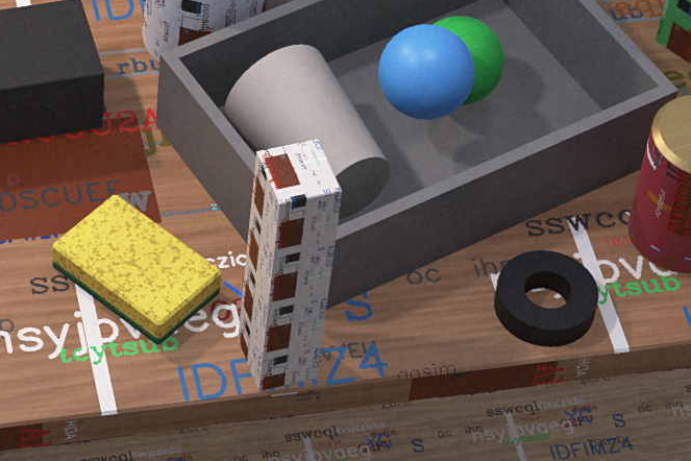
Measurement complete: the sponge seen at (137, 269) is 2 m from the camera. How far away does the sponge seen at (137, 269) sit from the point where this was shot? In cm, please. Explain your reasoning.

Distance = 200.0 cm (from the question)
So the depth is 200.0 cm.
